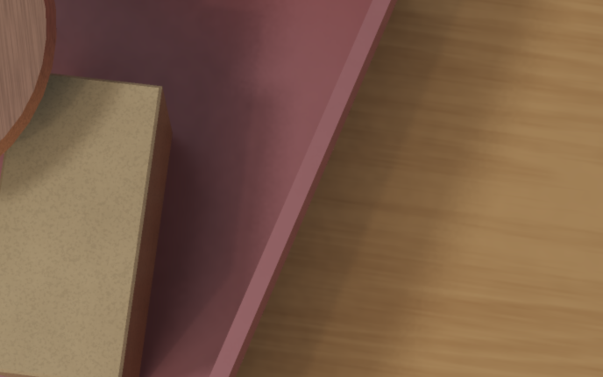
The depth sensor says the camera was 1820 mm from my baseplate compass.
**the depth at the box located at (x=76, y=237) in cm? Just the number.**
29.6

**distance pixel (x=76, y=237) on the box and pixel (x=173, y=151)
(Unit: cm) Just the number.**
6.6

